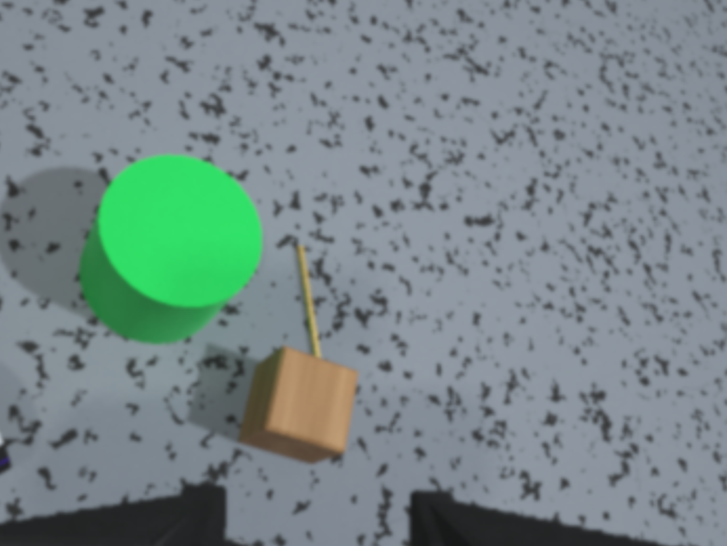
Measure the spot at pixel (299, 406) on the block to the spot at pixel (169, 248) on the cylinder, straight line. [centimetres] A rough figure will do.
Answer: 6 centimetres.
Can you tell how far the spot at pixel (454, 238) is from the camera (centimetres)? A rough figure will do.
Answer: 33 centimetres.
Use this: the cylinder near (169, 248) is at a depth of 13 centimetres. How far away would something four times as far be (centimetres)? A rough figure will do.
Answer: 52 centimetres.
